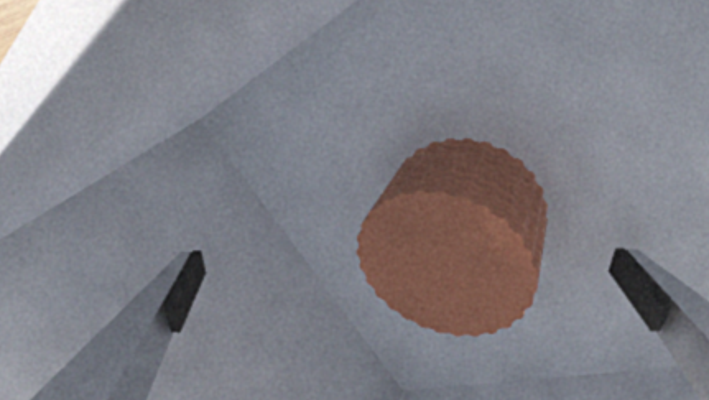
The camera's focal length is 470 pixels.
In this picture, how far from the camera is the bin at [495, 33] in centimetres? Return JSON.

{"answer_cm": 9.4}

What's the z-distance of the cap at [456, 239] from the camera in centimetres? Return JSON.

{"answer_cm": 9.4}

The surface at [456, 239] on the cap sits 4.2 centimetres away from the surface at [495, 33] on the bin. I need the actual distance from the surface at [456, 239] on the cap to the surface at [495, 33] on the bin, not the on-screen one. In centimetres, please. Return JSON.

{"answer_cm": 4.2}

